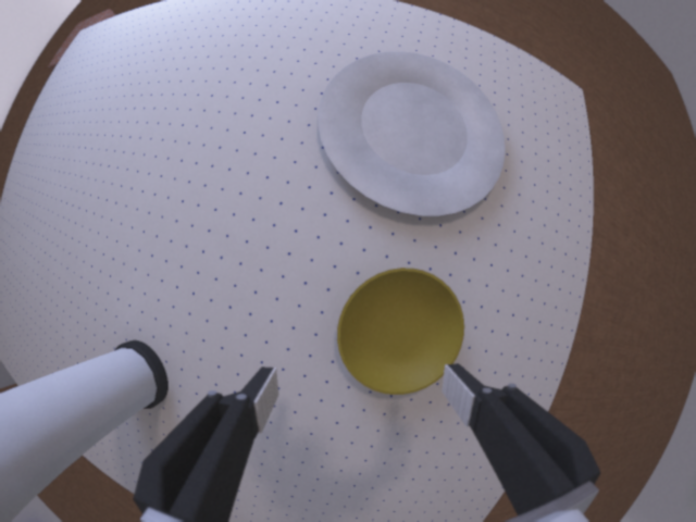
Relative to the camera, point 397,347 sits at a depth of 26.5 centimeters.
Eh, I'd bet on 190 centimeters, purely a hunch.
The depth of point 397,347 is 26.5 centimeters.
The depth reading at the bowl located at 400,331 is 26.6 centimeters.
